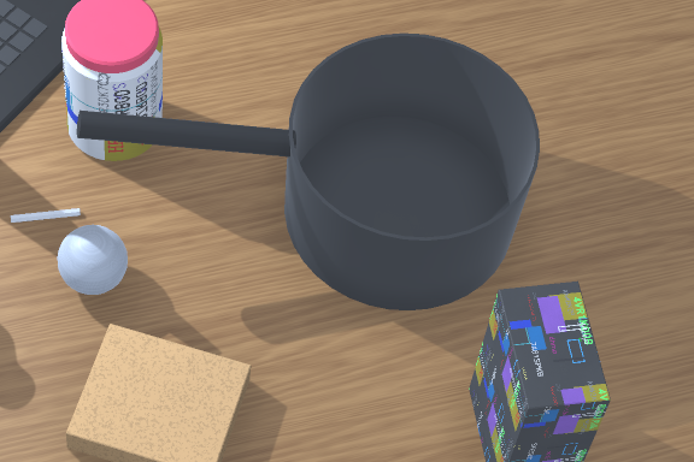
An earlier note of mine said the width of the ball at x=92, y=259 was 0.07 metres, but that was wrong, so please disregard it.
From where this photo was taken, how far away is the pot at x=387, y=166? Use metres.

The distance from the camera to the pot at x=387, y=166 is 1.65 metres.

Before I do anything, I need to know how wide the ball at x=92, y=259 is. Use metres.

The width of the ball at x=92, y=259 is 0.05 metres.

